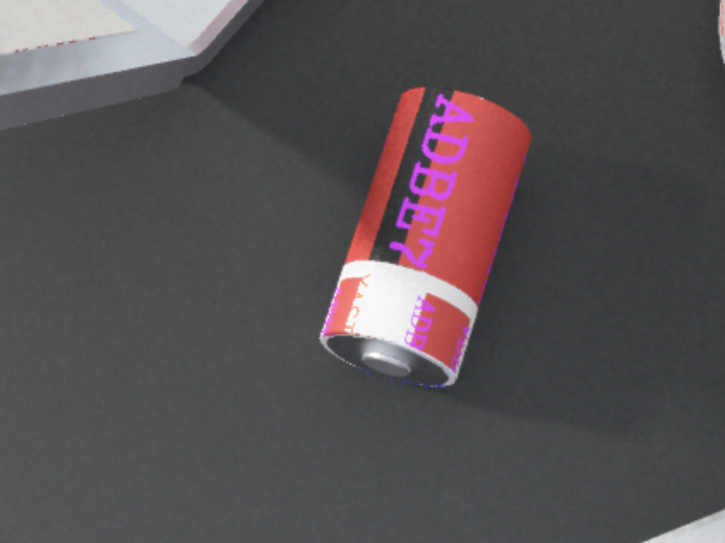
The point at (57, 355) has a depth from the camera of 43 centimetres.
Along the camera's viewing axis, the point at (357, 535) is 42 centimetres out.
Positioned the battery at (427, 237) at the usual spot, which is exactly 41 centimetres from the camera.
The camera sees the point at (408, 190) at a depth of 41 centimetres.
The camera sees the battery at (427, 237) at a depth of 41 centimetres.
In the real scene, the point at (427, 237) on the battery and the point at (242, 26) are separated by 7 centimetres, point to point.
